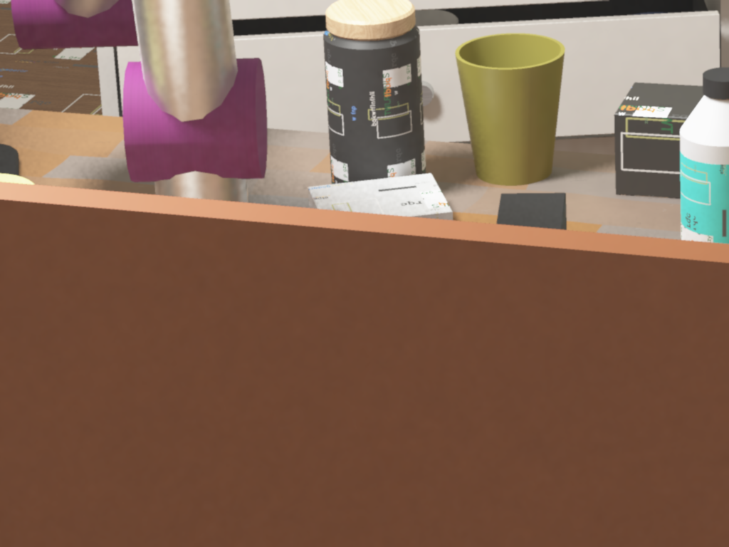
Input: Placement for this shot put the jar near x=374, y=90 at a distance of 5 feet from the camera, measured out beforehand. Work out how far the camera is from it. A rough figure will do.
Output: 5 feet
